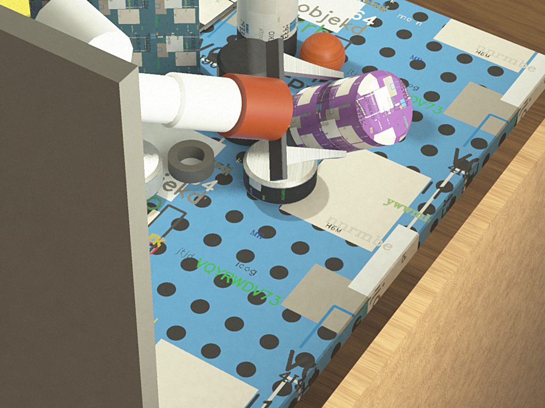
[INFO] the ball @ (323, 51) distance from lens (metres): 1.78
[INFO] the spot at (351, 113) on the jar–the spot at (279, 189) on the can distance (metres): 0.32
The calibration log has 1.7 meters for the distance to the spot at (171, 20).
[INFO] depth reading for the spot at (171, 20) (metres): 1.7
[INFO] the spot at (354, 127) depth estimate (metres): 1.33
